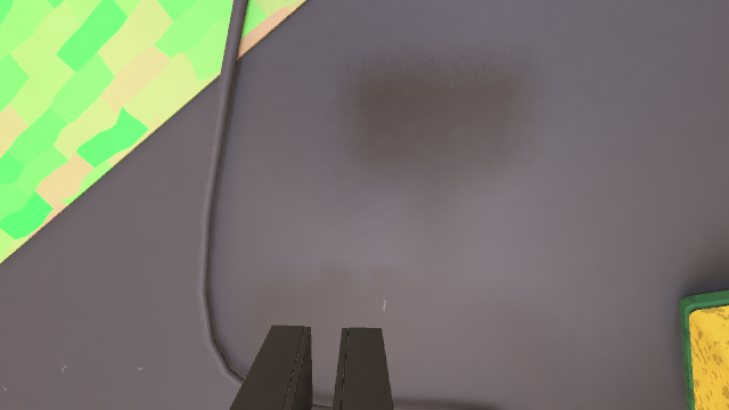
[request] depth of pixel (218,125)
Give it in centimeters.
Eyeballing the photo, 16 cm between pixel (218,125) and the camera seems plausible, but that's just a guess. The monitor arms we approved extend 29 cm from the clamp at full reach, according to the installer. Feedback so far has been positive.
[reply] 14.2
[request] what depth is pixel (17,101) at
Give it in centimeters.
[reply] 15.4
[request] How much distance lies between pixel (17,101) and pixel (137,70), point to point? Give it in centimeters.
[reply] 4.9
